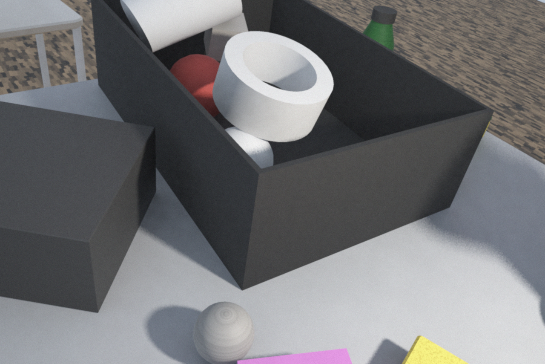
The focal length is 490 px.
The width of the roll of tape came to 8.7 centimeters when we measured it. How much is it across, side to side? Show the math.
Physical span = 8.7 cm (given)
Answer: 8.7 cm
